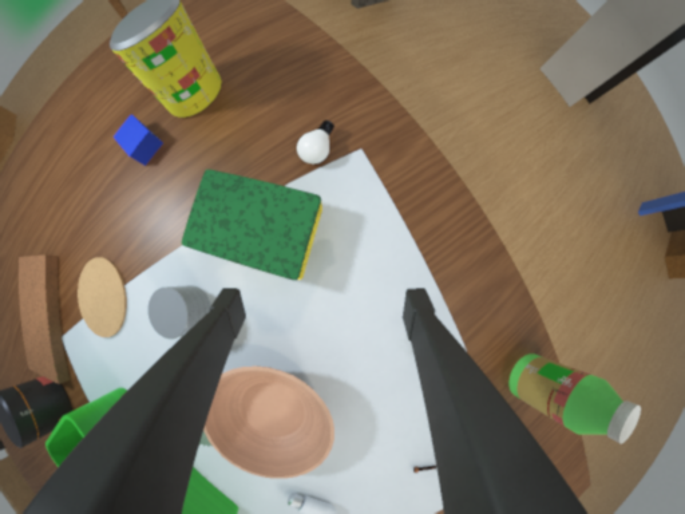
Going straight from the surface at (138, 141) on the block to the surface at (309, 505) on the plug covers 39.6 centimeters.
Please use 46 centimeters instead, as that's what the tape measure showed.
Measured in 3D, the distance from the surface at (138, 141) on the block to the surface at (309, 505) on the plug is 46 centimeters.
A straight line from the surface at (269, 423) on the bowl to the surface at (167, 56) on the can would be 37.4 centimeters long.
